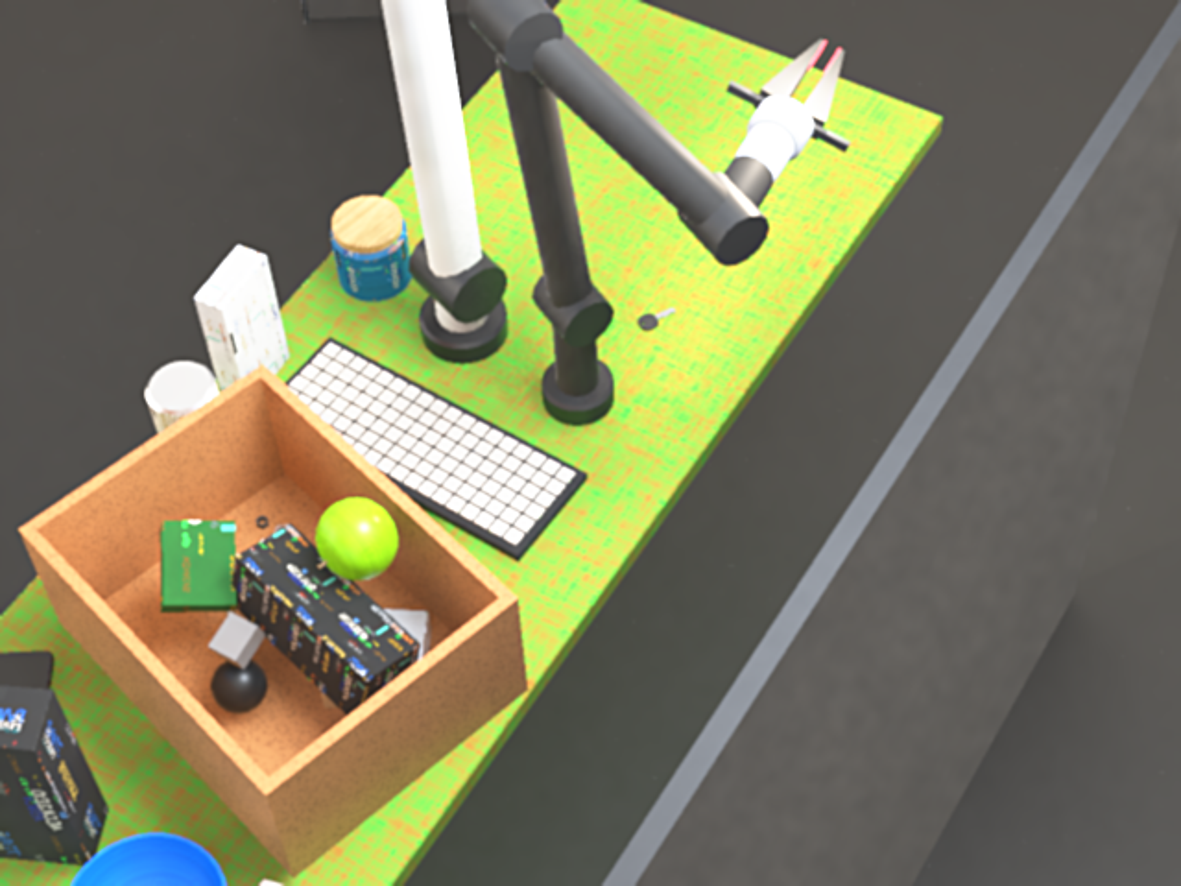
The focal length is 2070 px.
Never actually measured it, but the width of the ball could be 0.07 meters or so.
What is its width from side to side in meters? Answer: 0.05
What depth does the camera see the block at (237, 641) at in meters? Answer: 2.03
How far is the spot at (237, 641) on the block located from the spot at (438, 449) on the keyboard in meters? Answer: 0.35
